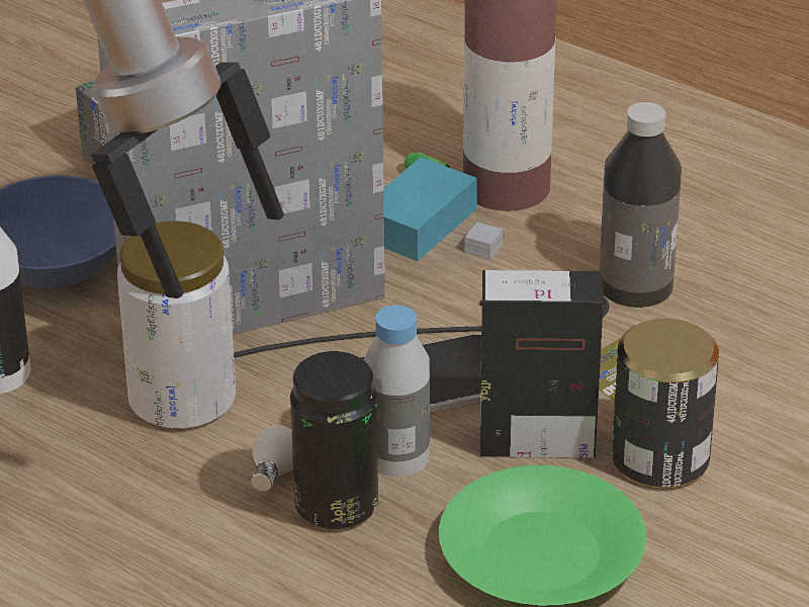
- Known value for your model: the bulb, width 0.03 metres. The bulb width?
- 0.03 metres.
